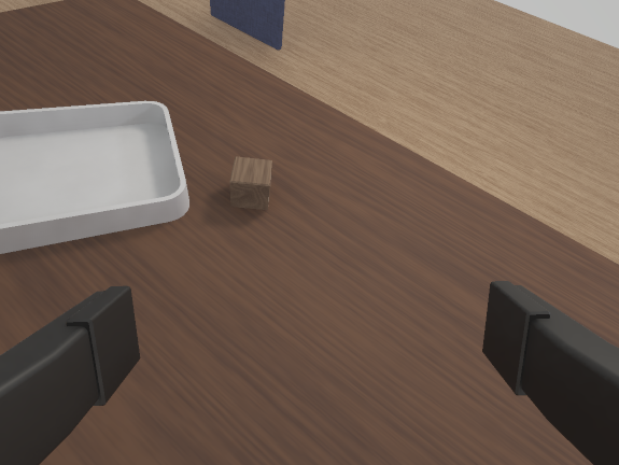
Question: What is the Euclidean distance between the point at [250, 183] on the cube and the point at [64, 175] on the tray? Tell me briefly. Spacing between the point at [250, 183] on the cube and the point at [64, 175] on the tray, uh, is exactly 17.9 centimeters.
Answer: I get 17.9 centimeters.

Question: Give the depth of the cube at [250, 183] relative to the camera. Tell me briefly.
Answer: 32.7 centimeters from the camera.

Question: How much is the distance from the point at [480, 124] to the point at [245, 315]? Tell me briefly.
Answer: Straight line: 198.7 centimeters.

